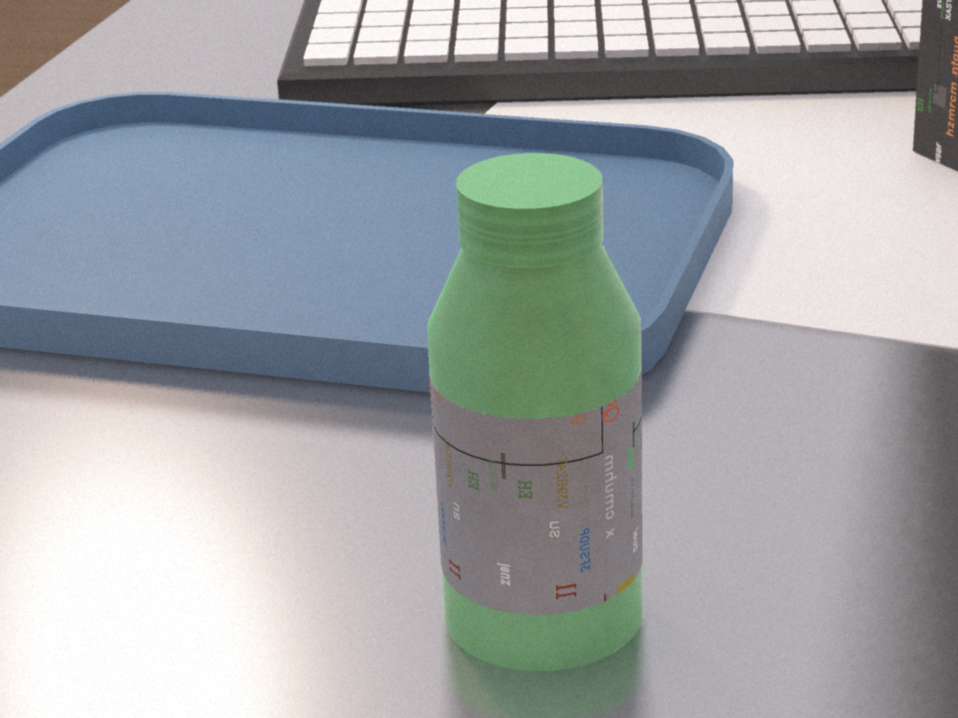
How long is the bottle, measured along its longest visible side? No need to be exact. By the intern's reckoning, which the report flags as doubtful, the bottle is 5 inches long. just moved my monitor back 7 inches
4 inches

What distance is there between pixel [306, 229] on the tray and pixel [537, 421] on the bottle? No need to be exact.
10 inches

